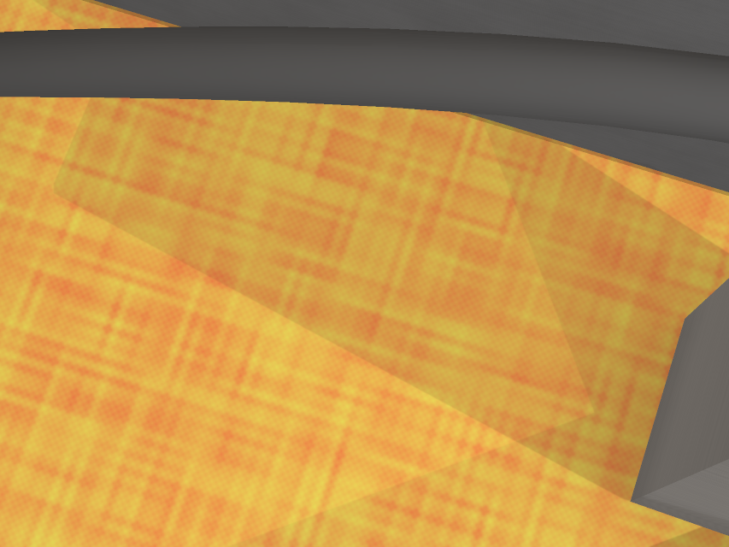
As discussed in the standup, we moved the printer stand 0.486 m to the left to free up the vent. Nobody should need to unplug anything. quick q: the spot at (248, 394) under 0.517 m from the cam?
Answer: yes
